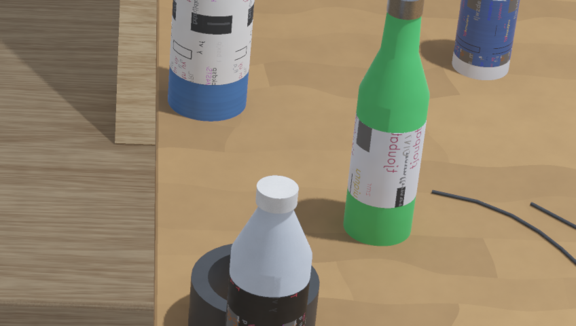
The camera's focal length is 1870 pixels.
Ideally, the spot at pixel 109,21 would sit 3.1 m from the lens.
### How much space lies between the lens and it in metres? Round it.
3.5

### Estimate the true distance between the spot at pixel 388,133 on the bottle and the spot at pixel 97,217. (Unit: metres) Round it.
1.4

